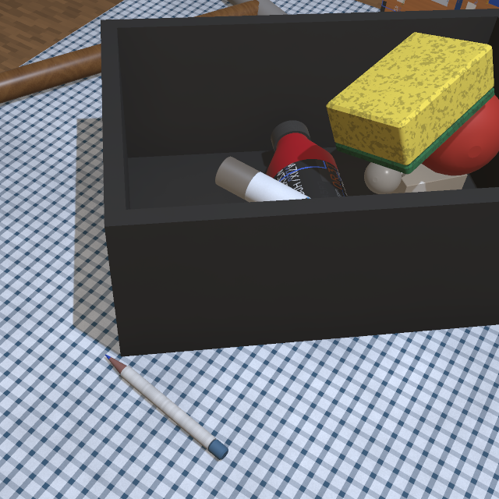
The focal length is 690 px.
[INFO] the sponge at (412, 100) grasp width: 69 millimetres
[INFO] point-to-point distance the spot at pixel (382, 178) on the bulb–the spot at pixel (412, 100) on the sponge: 73 millimetres
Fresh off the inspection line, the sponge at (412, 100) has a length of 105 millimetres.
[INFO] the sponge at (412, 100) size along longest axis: 105 millimetres
